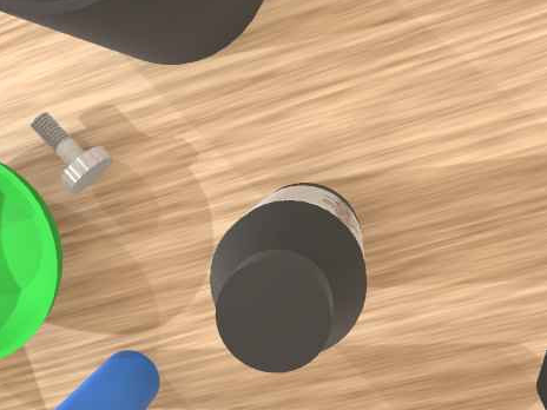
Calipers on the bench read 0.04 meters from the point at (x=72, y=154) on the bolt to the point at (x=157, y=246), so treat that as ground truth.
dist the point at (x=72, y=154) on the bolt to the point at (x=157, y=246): 0.04 meters
